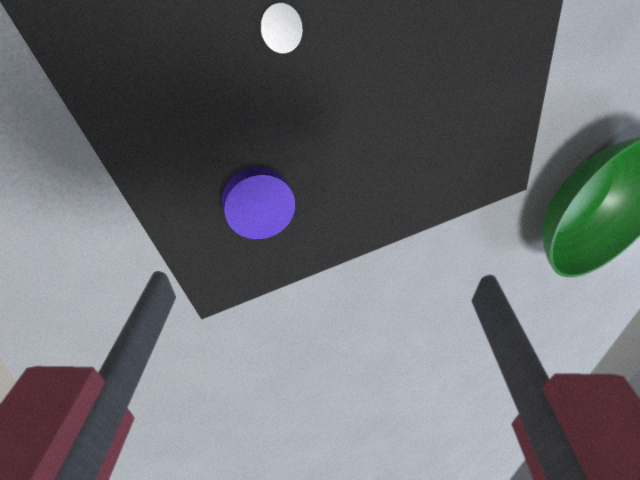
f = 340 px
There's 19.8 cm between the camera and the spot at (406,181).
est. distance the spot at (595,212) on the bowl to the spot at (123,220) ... 33.9 cm
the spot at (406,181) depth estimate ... 19.8 cm
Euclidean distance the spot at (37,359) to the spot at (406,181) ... 22.4 cm
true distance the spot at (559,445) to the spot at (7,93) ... 18.5 cm
